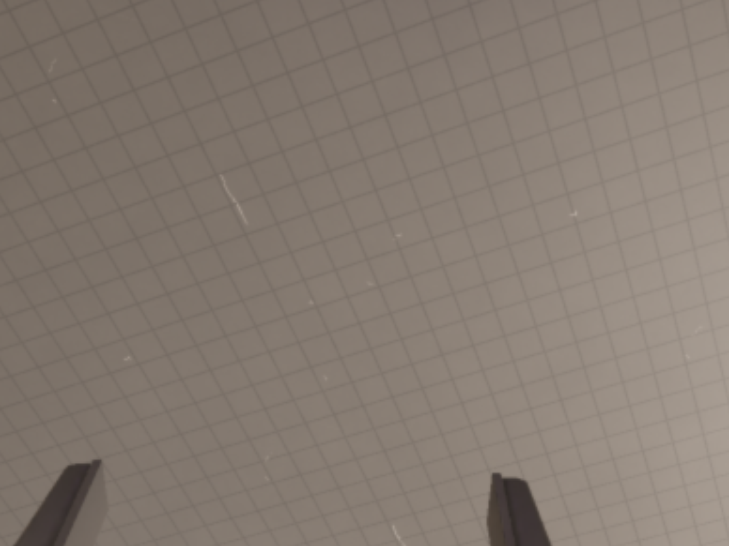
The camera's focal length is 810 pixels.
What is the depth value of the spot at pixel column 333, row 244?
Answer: about 374 mm
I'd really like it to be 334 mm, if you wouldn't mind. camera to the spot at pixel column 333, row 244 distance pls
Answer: about 374 mm
